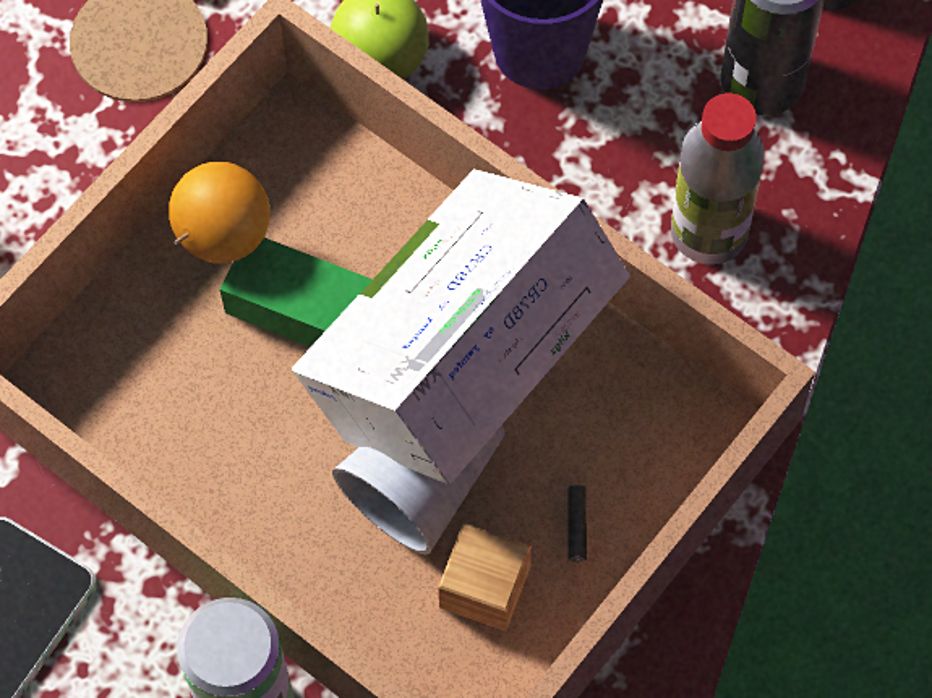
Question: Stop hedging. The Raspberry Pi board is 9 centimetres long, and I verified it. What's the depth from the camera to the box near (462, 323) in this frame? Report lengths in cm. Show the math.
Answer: Actual span ~ 18.9 cm
Edge pixels: (353, 445), (578, 198)
Span in pixels = sqrt((578 - 353)**2 + (445 - 198)**2) = 334 px
Focal length ~ 2620 px
Distance from the camera = focal length * actual span / span in pixels = 2620 * 18.9 / 334 = 148.3 cm
